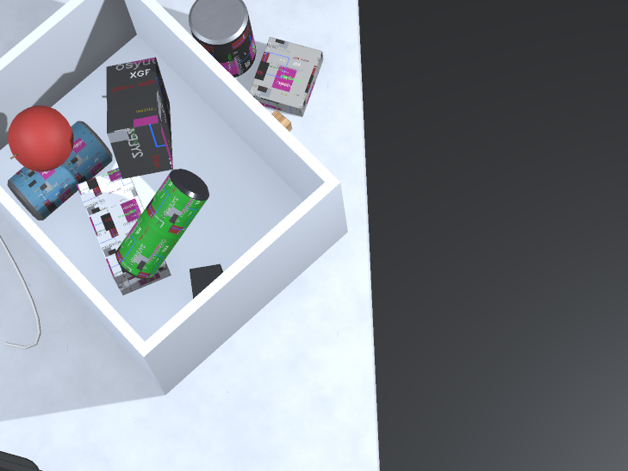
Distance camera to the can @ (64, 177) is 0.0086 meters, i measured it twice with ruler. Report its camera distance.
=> About 2.22 meters, going by the photo. Is 0.0086 meters a typo?
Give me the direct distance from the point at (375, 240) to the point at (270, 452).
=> approximately 0.81 meters
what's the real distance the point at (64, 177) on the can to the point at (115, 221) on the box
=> approximately 0.09 meters
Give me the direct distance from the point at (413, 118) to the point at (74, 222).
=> approximately 0.87 meters
